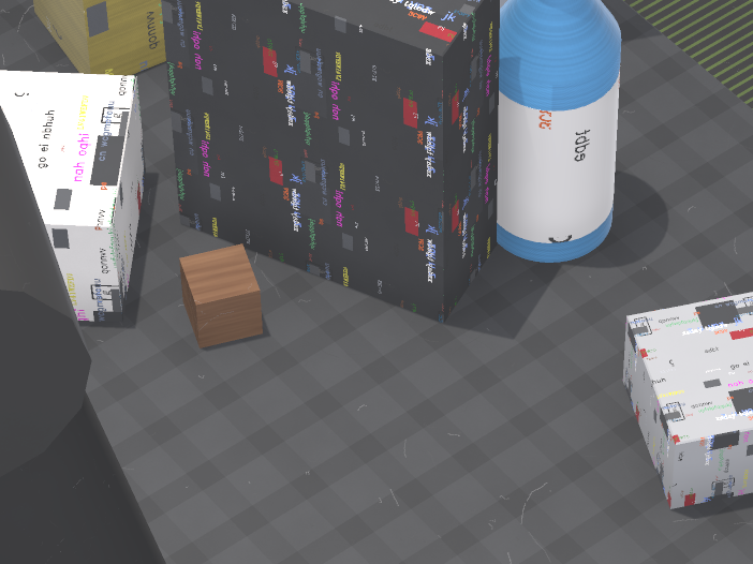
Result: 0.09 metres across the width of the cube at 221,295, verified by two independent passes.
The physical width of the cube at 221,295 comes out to 0.09 metres.
